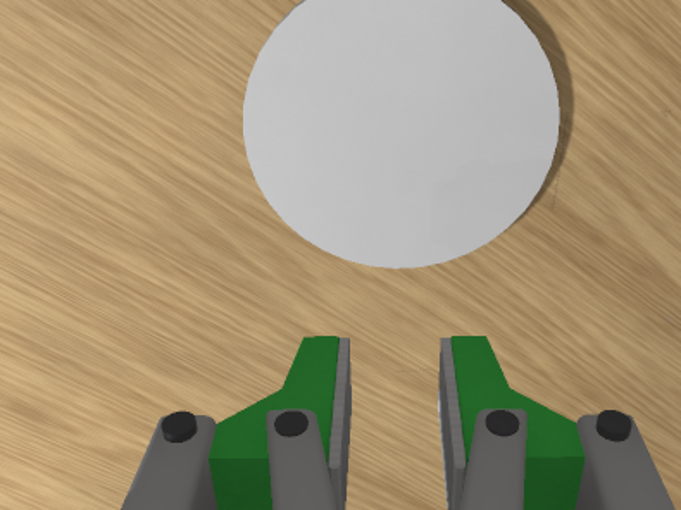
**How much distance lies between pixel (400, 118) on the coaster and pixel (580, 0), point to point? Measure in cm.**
5.7 centimetres

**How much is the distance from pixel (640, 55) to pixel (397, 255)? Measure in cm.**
9.1 centimetres

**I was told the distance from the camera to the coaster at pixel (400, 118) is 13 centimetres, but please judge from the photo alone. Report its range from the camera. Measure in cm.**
20.2 centimetres

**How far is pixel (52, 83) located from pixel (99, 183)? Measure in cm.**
3.1 centimetres

